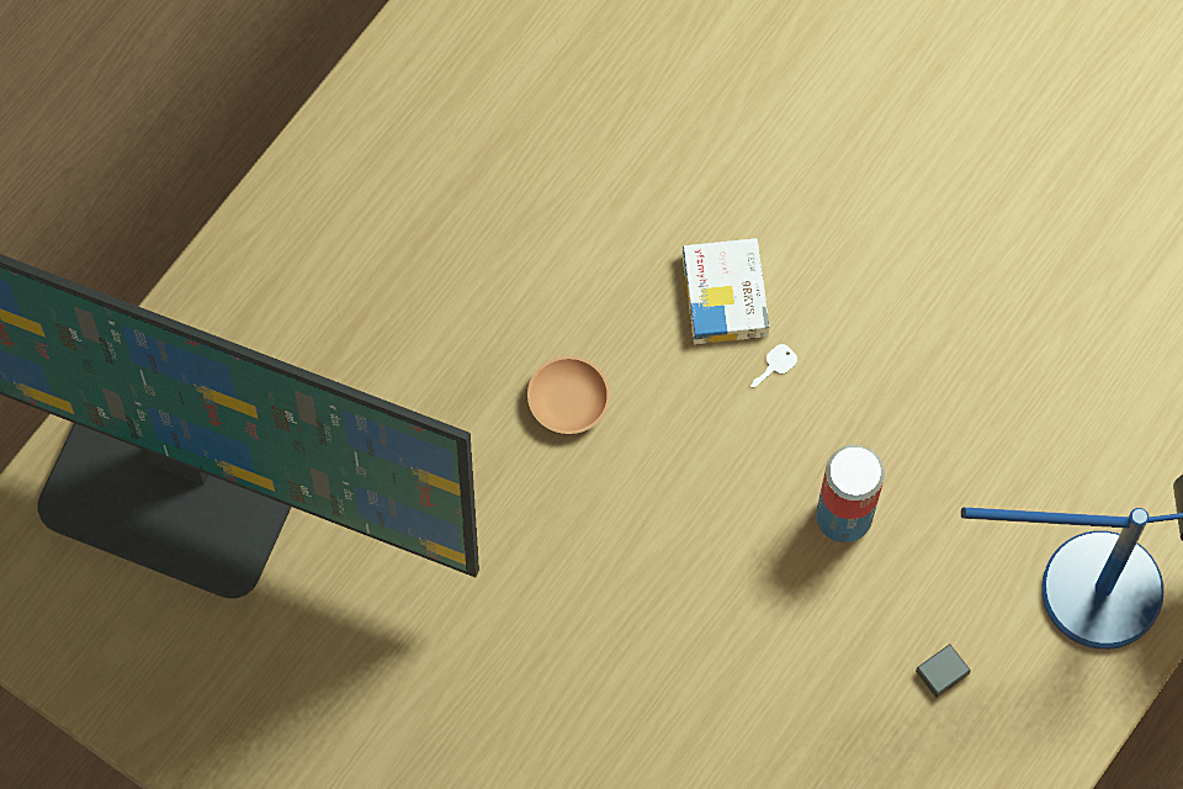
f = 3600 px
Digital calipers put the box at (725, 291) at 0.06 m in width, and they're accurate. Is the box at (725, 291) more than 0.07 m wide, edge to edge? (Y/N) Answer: N
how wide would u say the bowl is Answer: ~0.06 m
